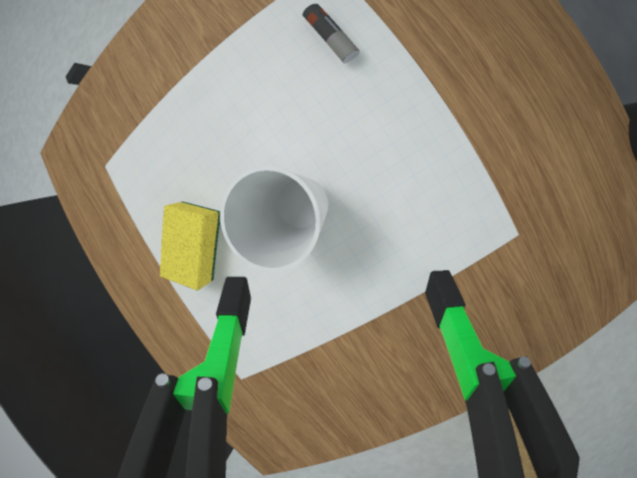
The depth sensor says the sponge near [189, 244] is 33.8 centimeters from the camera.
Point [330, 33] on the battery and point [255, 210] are 19.2 centimeters apart.
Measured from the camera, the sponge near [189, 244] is 33.8 centimeters away.
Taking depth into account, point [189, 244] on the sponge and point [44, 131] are 218.8 centimeters apart.
